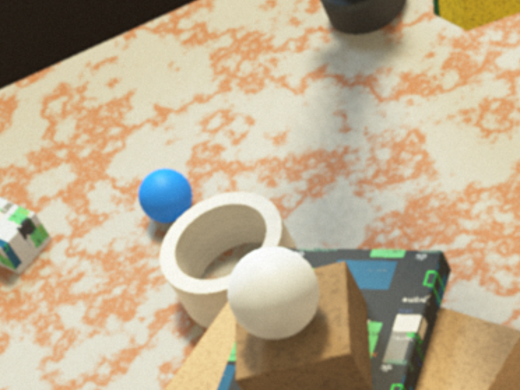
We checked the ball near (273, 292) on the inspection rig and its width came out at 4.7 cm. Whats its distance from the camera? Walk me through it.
True span = 4.7 cm (given)
Edge pixels: (228, 293), (319, 293)
Span in the image = 319 - 228 = 91 px
Focal length ≈ 1780 px
Distance = focal length × true span / span in the image = 1780 × 4.7 / 91 = 91.9 cm
